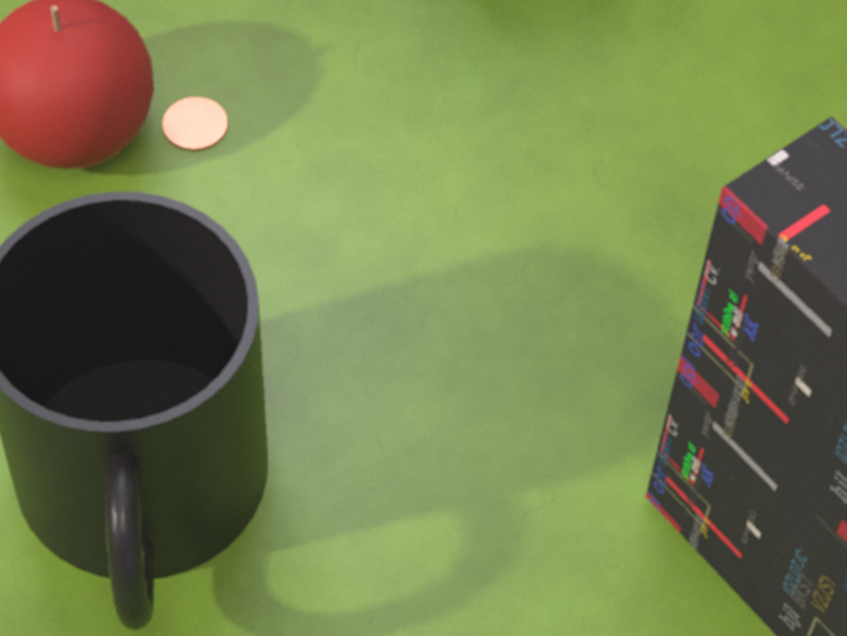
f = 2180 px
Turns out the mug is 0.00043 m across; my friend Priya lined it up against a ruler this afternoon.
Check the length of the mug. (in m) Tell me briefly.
0.123 m end to end.
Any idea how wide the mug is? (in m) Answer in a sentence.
0.00043 m can't be right. It looks like about 0.081 m.
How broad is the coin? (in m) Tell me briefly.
roughly 0.023 m
